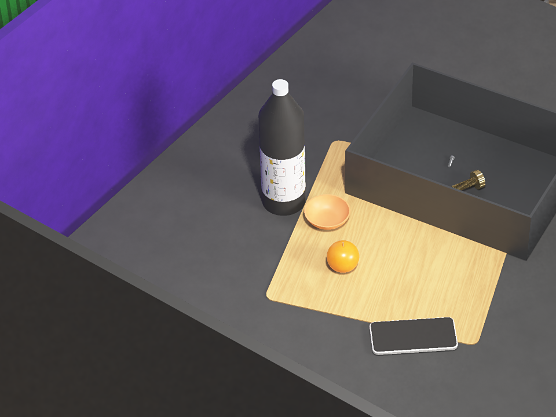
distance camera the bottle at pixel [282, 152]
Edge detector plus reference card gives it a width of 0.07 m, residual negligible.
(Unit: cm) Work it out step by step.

Actual span = 7.0 cm (given)
Endpoints: (259, 148), (304, 147)
Apparent span = √((304 − 259)² + (148 − 147)²) = 45 px
Focal length ≈ 1820 px
Depth = focal length × actual span / apparent span = 1820 × 7.0 / 45 = 283.1 cm
